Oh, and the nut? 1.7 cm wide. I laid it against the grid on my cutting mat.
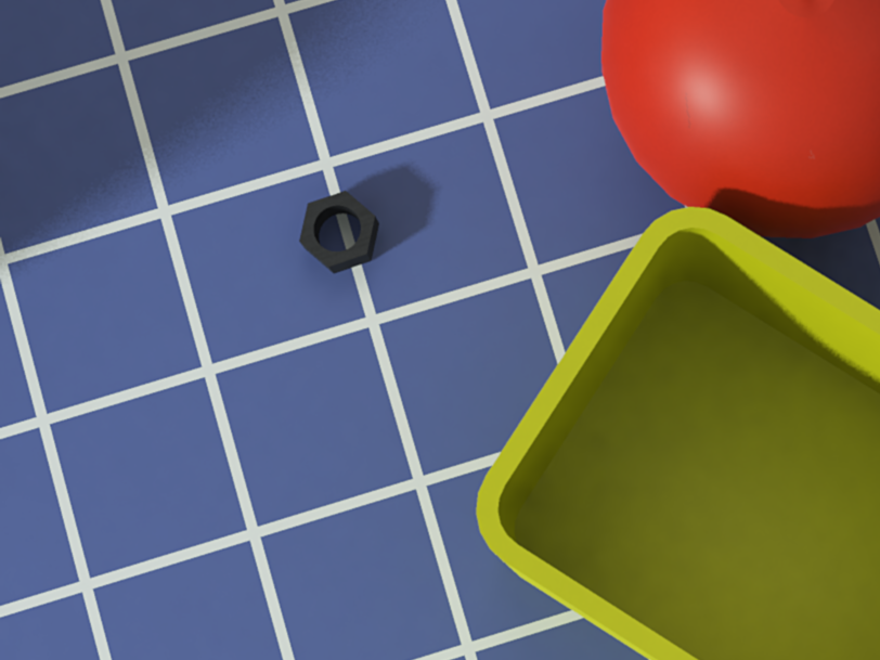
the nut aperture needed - 1.7 cm
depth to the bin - 40.7 cm
